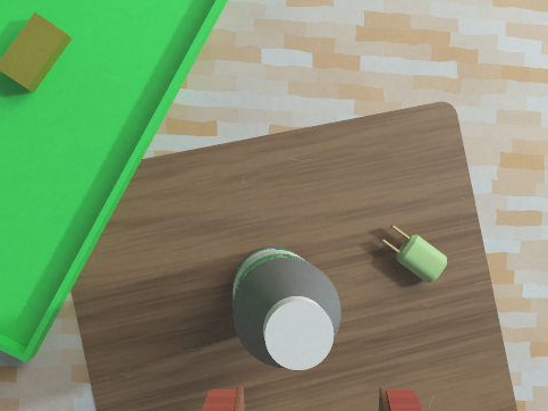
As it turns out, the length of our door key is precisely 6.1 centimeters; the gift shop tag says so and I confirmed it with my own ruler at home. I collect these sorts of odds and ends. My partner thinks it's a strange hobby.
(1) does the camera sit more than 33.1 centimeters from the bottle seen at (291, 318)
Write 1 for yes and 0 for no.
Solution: 0
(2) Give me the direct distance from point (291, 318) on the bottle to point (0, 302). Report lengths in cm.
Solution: 25.5
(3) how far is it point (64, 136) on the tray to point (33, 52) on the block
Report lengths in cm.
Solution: 5.9
